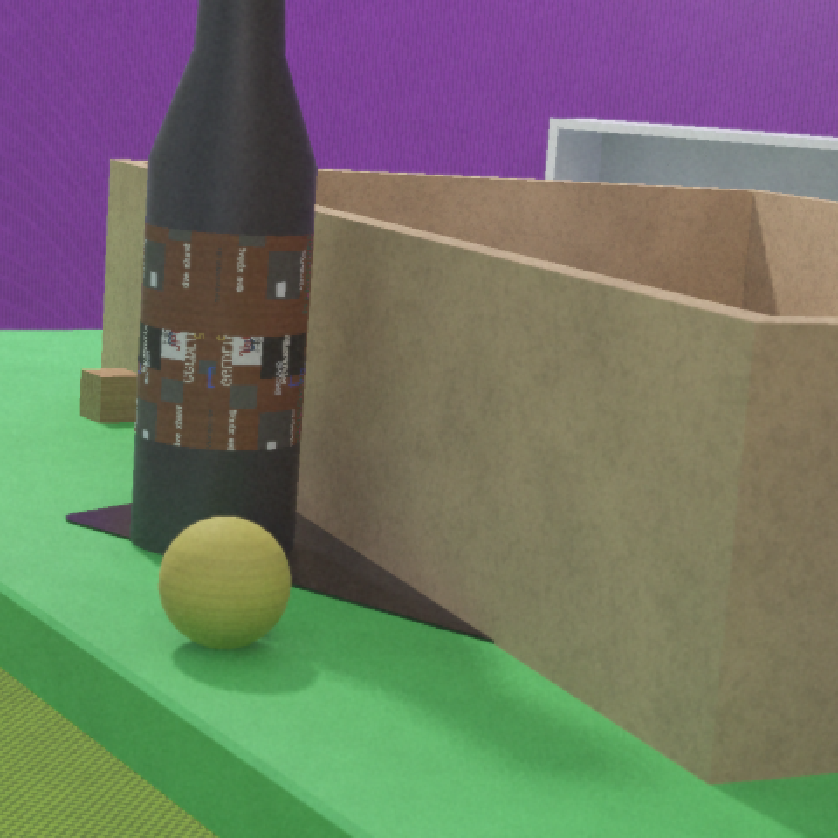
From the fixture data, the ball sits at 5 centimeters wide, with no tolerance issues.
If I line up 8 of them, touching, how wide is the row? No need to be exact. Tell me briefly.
Going by the figure you gave, it's 40 centimeters.
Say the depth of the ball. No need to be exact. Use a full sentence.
Seen from the camera, the ball lies at a depth of 74 centimeters.
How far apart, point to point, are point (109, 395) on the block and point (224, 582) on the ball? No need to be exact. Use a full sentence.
Measured in 3D, the distance from point (109, 395) on the block to point (224, 582) on the ball is 49 centimeters.
